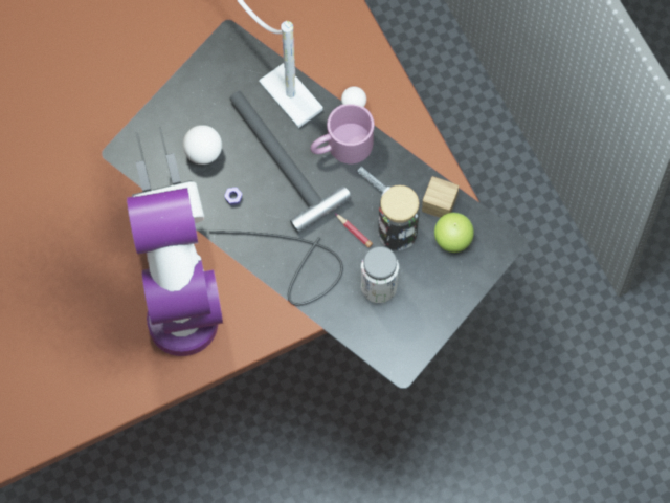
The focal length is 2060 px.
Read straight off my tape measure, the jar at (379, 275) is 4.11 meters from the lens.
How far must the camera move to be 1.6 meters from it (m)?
2.51

